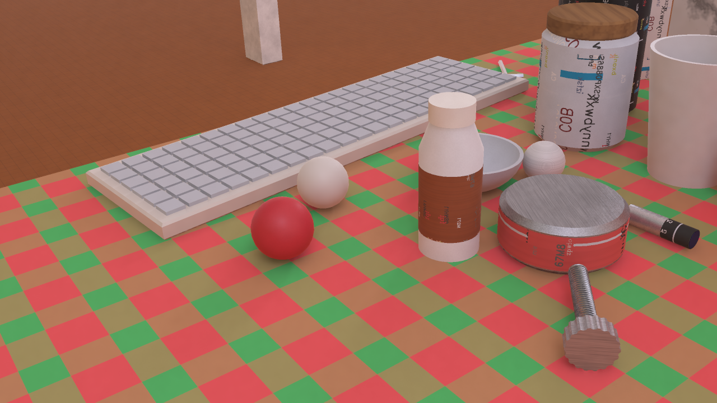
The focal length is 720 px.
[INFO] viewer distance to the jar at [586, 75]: 597 mm
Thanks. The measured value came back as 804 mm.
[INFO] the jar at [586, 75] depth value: 804 mm
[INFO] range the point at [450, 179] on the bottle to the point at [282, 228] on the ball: 152 mm
